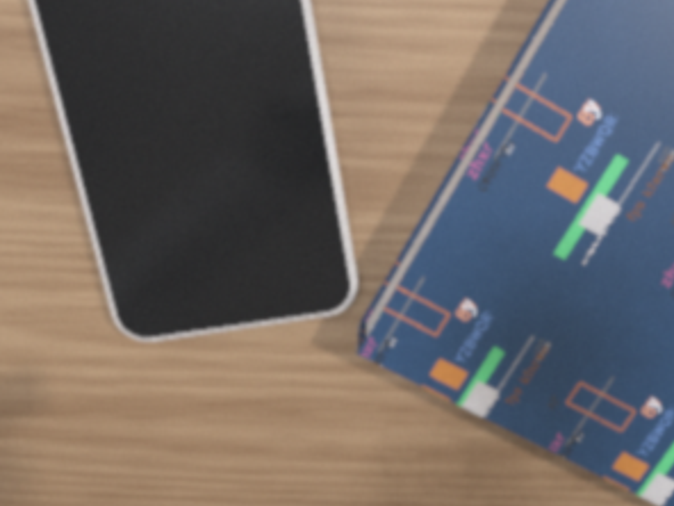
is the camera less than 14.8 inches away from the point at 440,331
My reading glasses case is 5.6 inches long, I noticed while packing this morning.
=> yes
